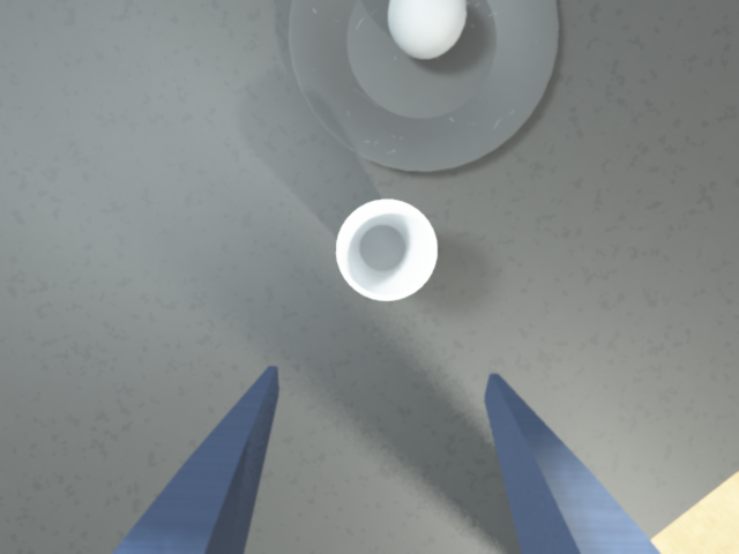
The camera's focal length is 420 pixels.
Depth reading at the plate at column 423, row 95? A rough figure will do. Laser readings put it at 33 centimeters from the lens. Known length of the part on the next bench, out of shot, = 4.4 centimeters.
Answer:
33 centimeters
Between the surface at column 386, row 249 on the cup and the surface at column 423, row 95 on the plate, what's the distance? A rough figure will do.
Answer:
13 centimeters
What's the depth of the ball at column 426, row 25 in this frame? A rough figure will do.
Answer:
28 centimeters
